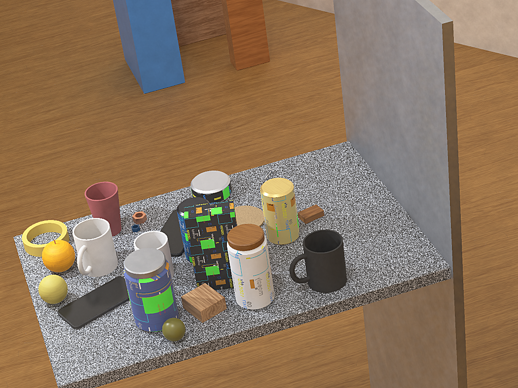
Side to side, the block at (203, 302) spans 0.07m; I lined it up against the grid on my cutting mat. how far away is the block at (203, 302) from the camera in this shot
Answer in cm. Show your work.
True size ≈ 7.0 cm (given)
Edge pixels: (188, 311), (219, 293)
Apparent size = √((219 - 188)² + (311 - 293)²) = 36 px
Focal length ≈ 1260 px
Depth = focal length · true size / apparent size = 1260 · 7.0 / 36 = 245.0 cm
